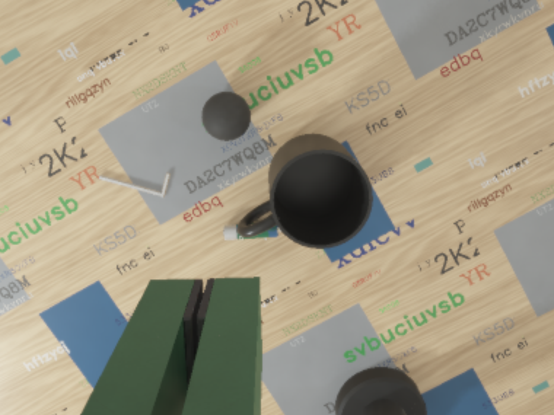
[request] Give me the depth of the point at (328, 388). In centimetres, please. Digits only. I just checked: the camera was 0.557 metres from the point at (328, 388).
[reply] 55.7
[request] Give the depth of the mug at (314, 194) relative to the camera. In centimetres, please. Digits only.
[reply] 49.1
